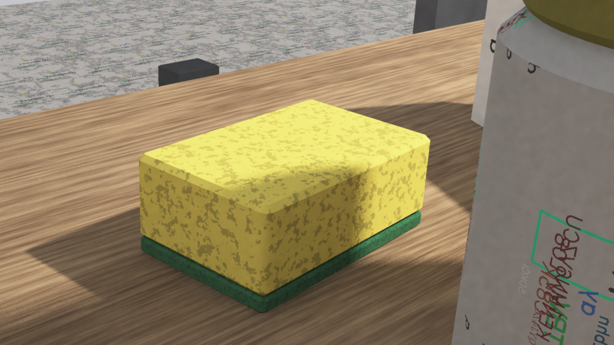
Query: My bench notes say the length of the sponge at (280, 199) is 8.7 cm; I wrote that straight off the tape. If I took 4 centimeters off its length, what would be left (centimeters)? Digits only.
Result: 4.7
